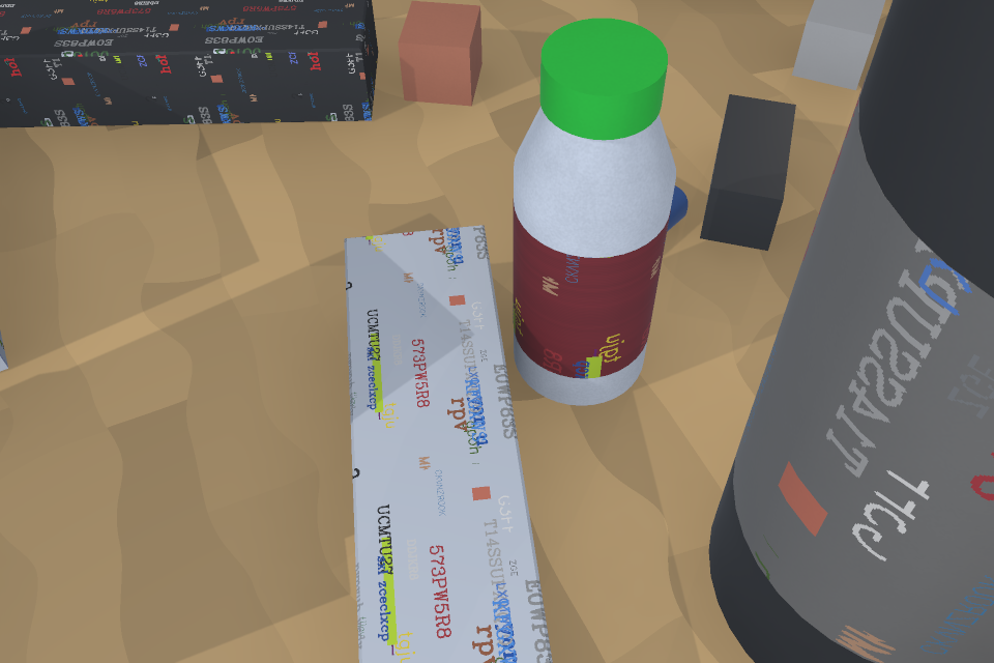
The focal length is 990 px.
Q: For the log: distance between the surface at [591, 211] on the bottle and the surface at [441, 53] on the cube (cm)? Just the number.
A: 16.5
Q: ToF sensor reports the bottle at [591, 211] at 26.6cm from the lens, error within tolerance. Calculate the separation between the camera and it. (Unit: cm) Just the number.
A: 26.6
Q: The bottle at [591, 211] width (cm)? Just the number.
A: 4.4
